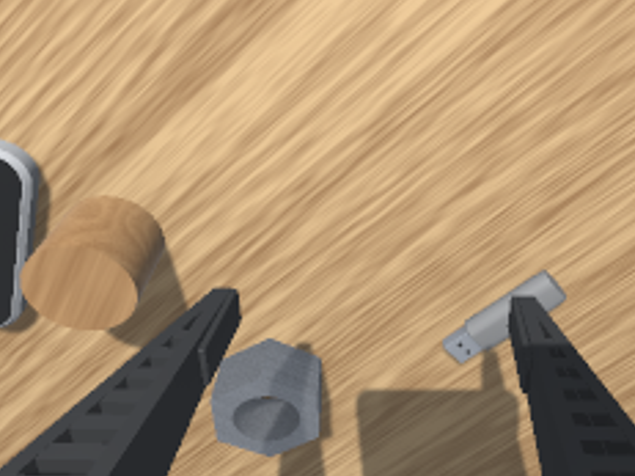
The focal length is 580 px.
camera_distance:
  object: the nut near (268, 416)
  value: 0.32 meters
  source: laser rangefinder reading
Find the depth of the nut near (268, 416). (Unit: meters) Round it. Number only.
0.32

